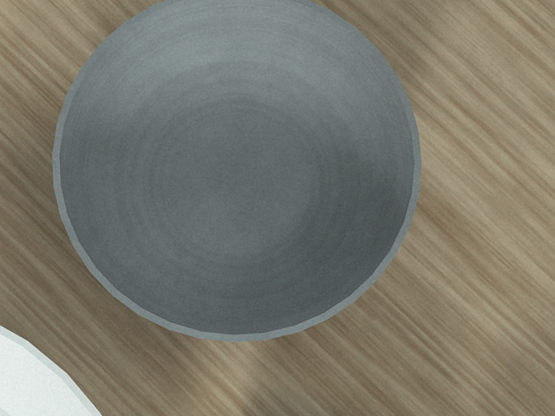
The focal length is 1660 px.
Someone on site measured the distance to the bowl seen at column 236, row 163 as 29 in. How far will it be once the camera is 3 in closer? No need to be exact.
26 in
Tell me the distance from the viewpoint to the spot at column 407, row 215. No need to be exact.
about 27 in
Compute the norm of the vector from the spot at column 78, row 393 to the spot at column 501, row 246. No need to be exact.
about 8 in
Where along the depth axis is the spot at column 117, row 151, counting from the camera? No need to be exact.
about 29 in
